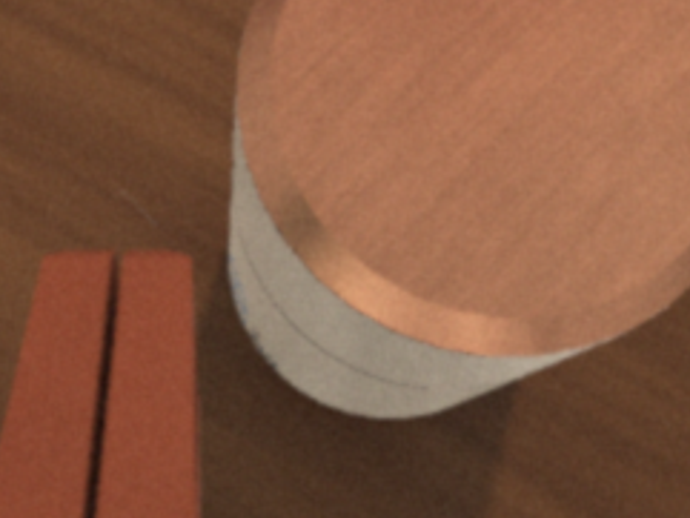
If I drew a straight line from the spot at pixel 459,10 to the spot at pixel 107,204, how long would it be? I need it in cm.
13.3
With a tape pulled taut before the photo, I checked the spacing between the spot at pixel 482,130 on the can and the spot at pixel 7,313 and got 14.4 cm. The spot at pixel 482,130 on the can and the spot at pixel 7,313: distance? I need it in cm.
14.4
